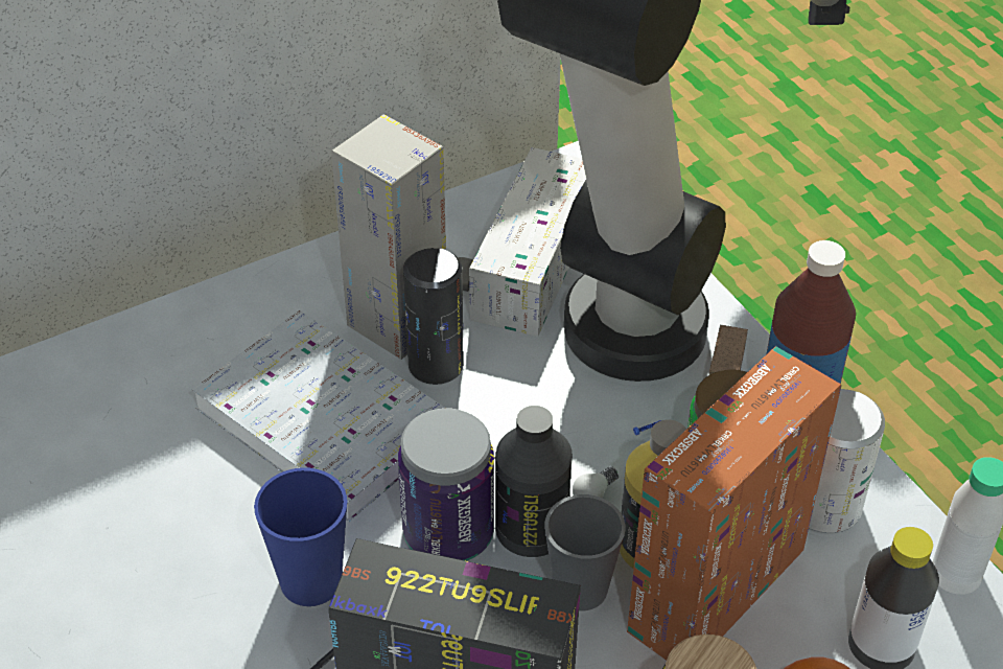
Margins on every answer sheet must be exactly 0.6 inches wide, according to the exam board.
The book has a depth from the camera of 58 inches.
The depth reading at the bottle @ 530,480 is 51.9 inches.
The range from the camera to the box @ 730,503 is 46.4 inches.
